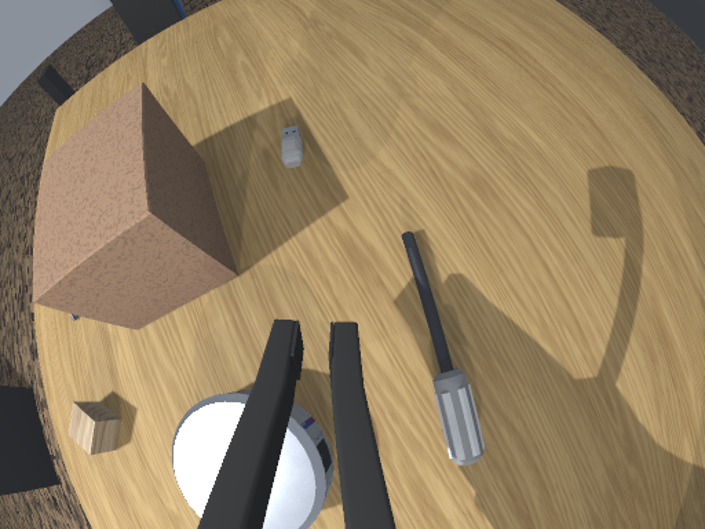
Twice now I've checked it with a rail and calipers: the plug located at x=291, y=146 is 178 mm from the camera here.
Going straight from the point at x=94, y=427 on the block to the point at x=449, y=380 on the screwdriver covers 191 mm.
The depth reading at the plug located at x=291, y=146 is 178 mm.
